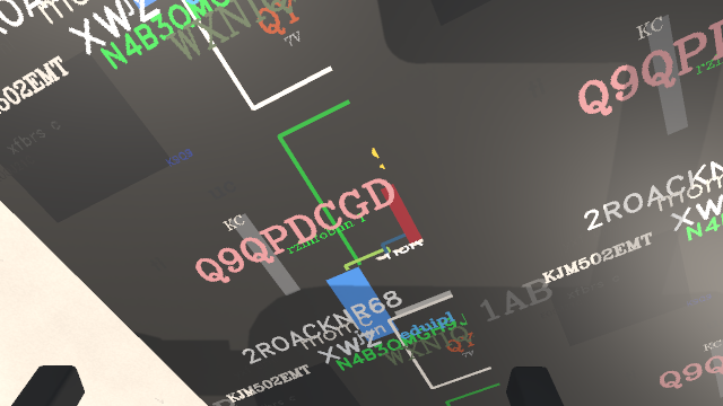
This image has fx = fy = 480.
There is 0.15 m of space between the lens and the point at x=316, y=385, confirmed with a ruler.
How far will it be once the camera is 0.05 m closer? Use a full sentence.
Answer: Going by the figure you gave, it's 0.1 m.
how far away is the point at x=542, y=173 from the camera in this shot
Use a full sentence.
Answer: The camera sees the point at x=542, y=173 at a depth of 0.116 m.
